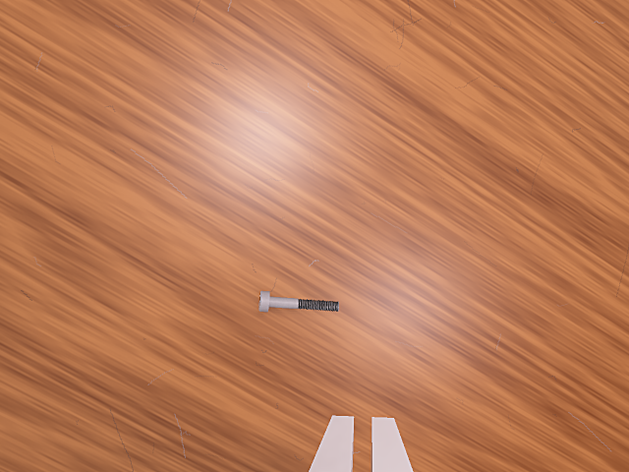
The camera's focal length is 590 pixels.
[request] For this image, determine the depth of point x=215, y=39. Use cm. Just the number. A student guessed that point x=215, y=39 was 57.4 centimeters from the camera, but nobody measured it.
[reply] 27.1
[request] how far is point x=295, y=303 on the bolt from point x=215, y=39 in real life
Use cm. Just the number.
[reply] 12.5
